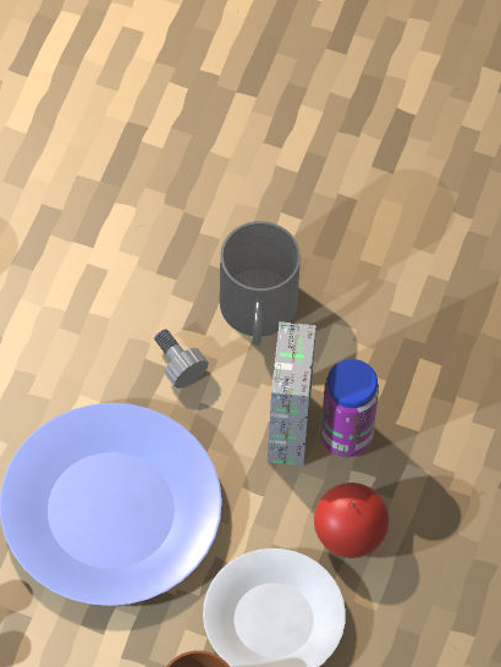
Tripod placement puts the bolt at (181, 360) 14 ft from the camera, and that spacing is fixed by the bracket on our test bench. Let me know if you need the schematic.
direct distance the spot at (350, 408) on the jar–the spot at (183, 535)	1 ft
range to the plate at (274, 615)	14 ft
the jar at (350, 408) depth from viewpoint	14 ft
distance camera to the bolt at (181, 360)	14 ft
